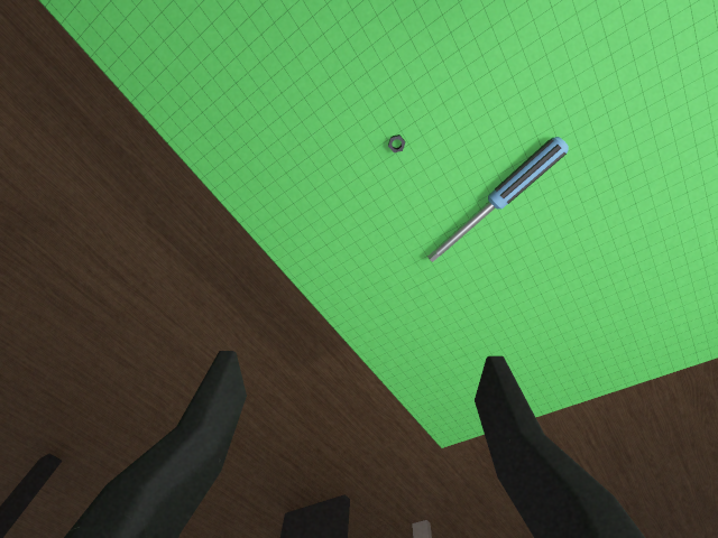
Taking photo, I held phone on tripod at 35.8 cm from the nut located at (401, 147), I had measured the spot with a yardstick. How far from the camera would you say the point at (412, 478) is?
About 215.9 cm.
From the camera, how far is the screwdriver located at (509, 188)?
About 36.1 cm.
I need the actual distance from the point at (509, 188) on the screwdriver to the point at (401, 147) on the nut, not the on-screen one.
About 11.6 cm.
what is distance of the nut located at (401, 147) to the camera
35.8 cm.
